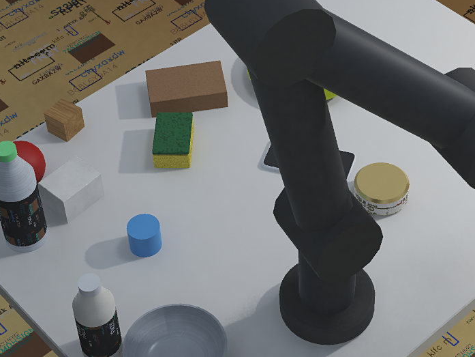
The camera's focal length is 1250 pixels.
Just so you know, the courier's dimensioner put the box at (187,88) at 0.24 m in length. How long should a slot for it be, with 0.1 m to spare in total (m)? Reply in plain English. That comes to 0.34 m.
